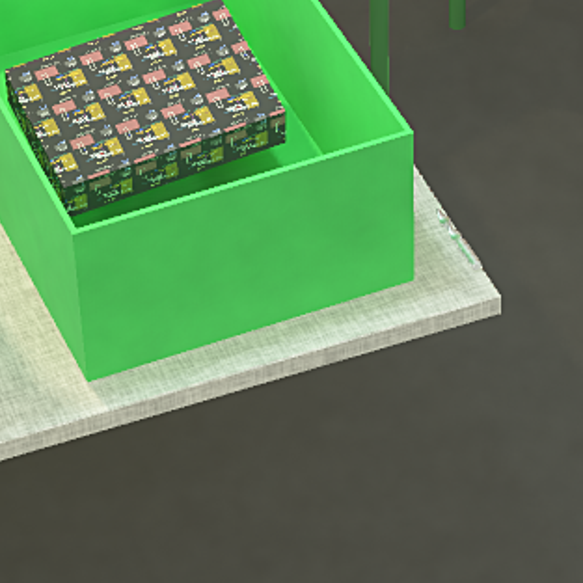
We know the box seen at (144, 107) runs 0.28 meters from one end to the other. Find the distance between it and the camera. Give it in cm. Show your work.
Real size = 28.0 cm (your figure)
Endpoints: (29, 146), (260, 66)
Size in pixels = sqrt((260 - 29)^2 + (146 - 66)^2) = 244 px
Focal length: about 3150 px
Distance from the camera = focal length * real size / size in pixels = 3150 * 28.0 / 244 = 361.5 cm
